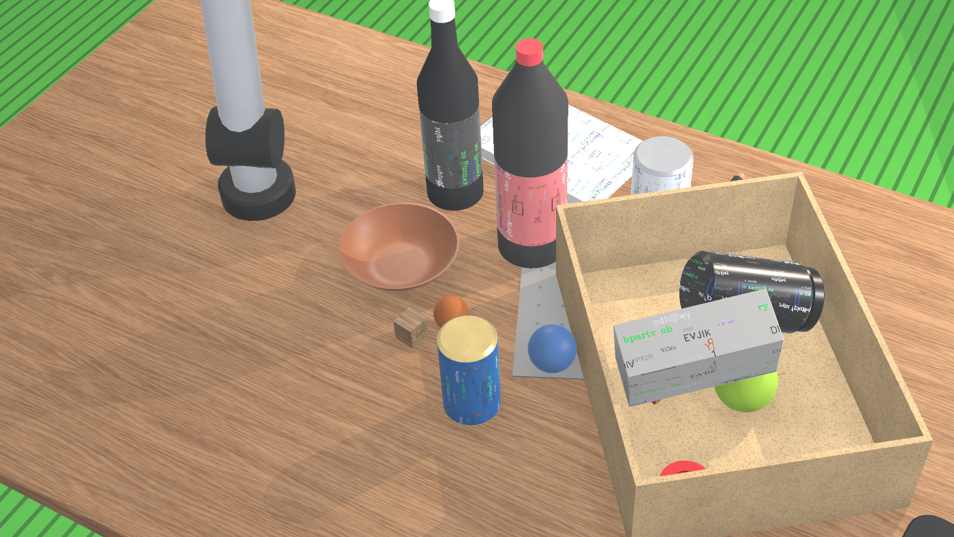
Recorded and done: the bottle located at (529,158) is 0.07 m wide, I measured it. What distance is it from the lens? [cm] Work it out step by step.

Physical size = 7.0 cm (given)
Edge pixels: (494, 153), (567, 153)
Size in the image = 567 - 494 = 73 px
Focal length ≈ 1280 px
Depth = focal length × physical size / size in the image = 1280 × 7.0 / 73 = 122.7 cm
